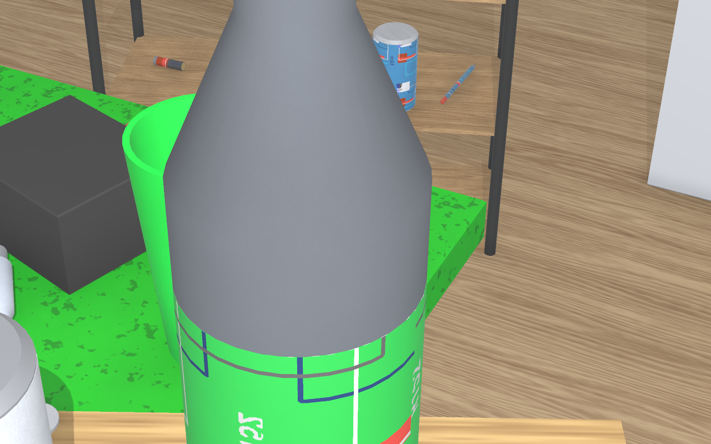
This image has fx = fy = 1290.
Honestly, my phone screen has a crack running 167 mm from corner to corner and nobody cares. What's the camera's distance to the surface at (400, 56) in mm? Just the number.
1850
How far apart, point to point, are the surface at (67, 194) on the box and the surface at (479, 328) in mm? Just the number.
1296
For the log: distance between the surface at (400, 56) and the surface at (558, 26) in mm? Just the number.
868
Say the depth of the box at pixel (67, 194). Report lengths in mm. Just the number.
604
